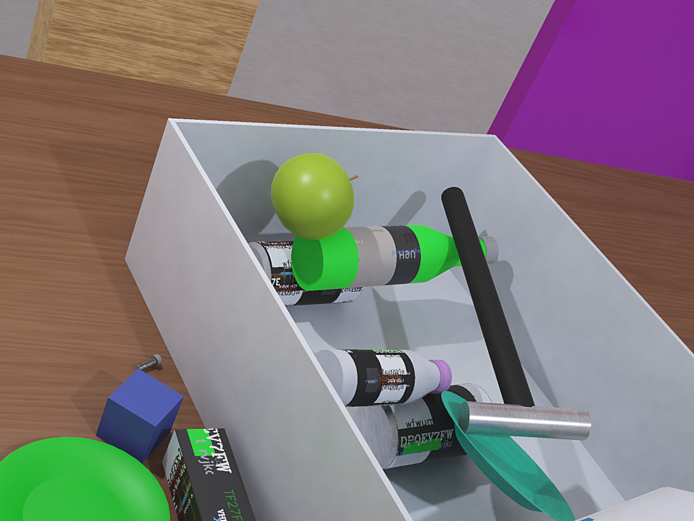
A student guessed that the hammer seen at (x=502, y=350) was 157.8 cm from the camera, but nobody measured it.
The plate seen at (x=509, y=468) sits 94.2 cm from the camera.
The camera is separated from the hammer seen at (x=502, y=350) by 96.4 cm.
